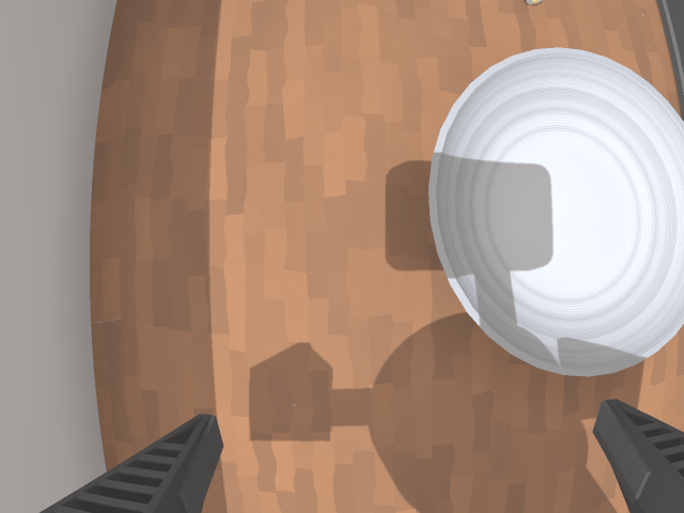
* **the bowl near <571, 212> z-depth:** 8 inches.
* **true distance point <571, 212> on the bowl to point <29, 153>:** 9.5 inches.
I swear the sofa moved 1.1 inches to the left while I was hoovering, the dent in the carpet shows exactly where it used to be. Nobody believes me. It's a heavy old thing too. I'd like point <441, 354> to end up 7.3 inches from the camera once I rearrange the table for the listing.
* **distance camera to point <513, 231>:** 8 inches.
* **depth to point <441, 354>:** 8 inches.
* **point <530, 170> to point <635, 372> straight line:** 4.6 inches.
